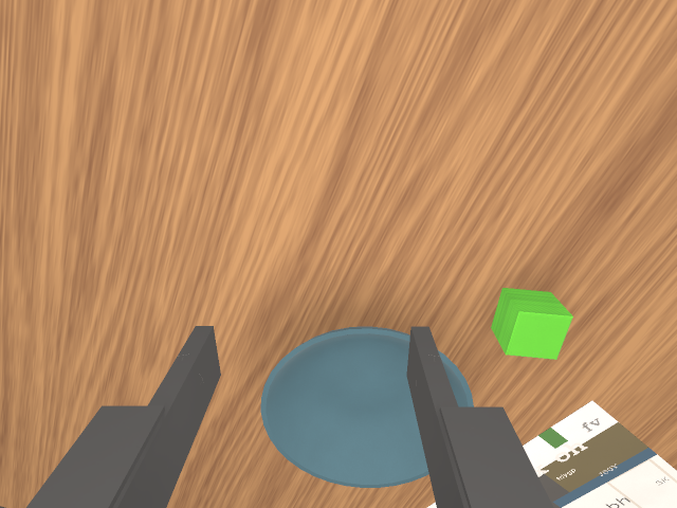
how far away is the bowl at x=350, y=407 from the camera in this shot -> 25 cm
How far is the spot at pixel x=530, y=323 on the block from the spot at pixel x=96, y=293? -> 24 cm
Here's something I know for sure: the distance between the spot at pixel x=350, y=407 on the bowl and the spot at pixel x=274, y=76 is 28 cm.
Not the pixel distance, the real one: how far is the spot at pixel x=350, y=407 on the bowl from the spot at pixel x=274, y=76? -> 28 cm
